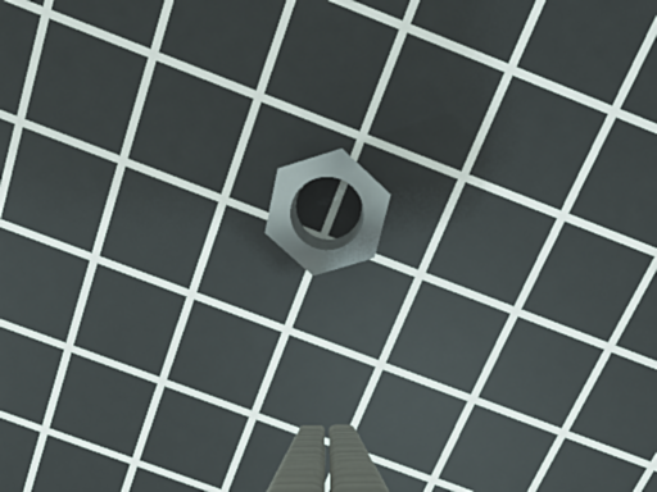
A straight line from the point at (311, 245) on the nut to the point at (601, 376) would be 4.2 in long.
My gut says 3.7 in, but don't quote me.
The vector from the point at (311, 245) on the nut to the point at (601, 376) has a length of 4.2 in.
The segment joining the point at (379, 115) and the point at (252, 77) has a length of 1.6 in.
